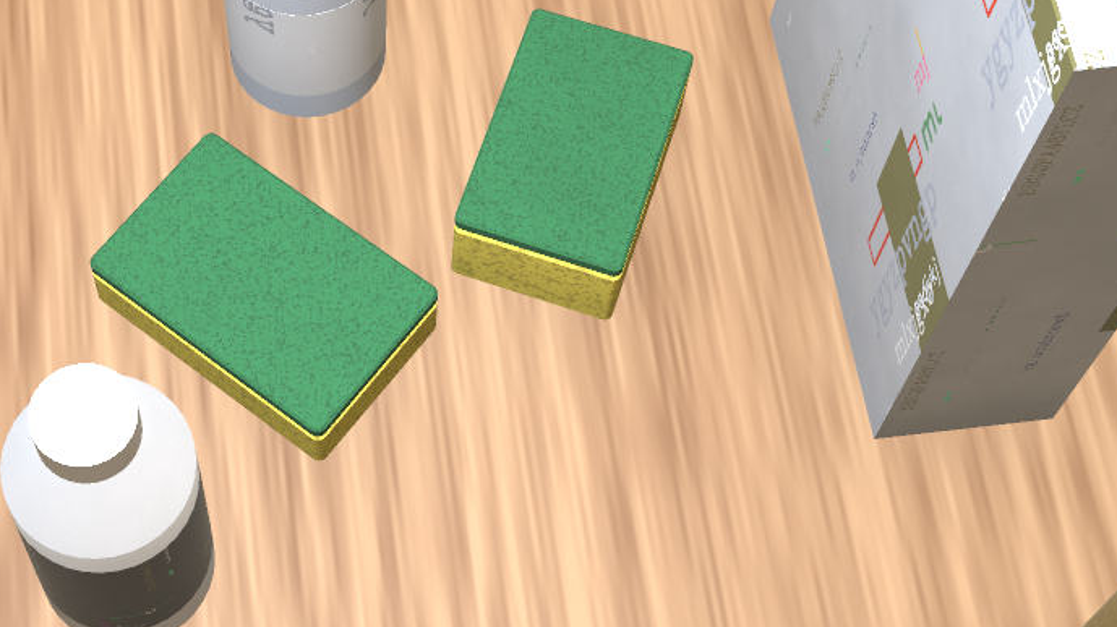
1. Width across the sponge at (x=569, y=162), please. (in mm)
56 millimeters
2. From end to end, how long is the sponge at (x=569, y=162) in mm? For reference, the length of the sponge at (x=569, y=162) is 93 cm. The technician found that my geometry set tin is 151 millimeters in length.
I think there's been a mix-up: it looks like 93 millimeters, not 93 cm.
